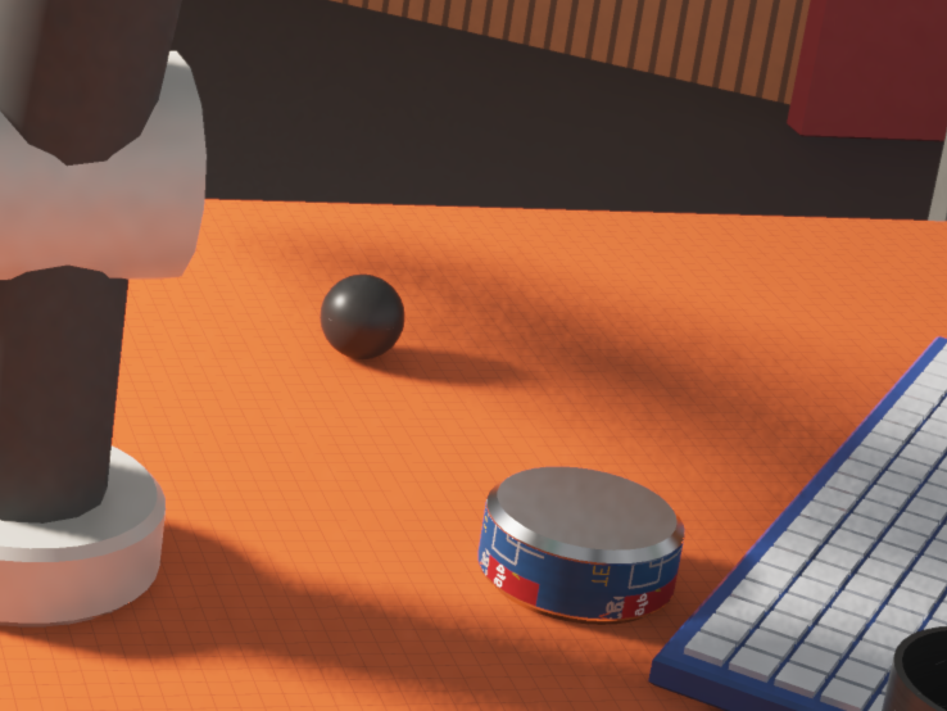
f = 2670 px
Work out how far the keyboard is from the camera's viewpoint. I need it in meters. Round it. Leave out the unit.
1.19
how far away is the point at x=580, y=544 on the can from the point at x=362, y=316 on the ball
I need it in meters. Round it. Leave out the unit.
0.25
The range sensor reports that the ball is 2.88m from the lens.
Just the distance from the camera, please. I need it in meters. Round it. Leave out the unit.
2.88
